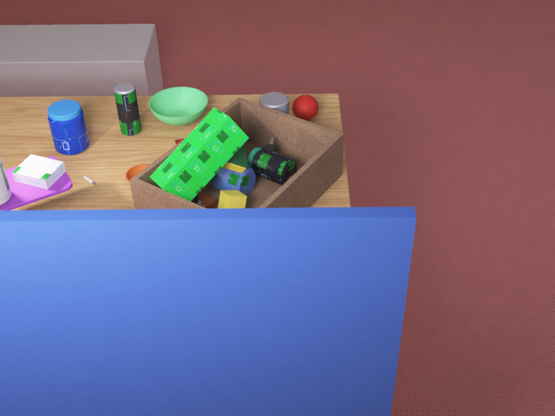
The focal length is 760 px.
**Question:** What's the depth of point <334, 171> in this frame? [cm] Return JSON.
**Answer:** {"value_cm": 178.4}

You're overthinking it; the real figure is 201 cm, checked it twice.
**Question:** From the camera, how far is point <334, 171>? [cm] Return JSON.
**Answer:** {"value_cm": 201}

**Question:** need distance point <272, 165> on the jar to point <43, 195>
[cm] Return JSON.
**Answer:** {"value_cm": 57.6}

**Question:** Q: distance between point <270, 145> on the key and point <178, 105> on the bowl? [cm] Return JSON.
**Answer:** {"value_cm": 43.7}

